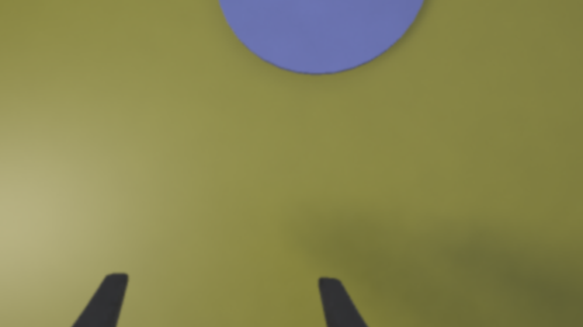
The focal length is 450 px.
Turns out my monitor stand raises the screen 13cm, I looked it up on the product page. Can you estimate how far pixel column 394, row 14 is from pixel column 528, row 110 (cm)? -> 6.7cm
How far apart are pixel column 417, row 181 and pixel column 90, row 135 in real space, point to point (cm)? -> 14.6cm
